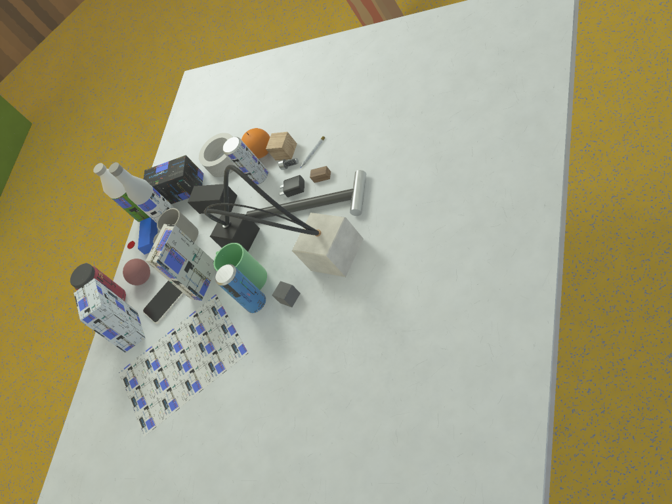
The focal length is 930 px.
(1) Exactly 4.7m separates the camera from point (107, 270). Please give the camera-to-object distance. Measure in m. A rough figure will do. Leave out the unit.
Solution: 4.7
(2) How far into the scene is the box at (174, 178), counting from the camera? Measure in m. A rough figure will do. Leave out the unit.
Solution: 2.9
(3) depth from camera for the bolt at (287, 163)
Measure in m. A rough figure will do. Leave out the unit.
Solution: 2.8
